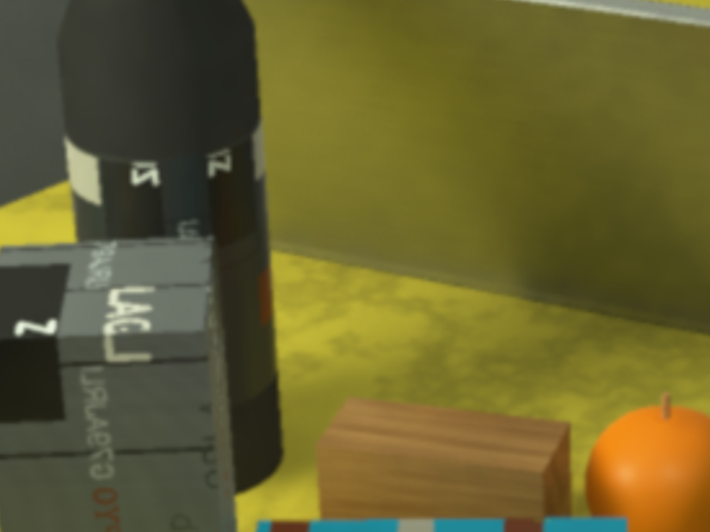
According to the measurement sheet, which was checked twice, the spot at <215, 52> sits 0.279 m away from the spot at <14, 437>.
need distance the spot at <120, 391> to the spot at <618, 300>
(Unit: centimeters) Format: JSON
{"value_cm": 50.9}

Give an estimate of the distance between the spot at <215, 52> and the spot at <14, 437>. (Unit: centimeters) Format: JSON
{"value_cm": 27.9}

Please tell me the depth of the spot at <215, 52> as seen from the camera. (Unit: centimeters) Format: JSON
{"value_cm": 134.7}

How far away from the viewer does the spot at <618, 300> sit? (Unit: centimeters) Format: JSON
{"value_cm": 157.4}

